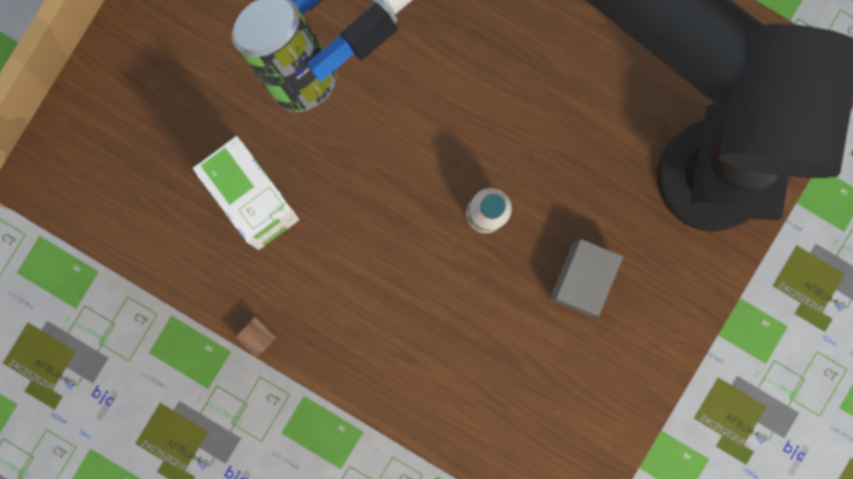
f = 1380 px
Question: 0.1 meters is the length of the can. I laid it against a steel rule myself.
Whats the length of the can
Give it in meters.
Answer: 0.1

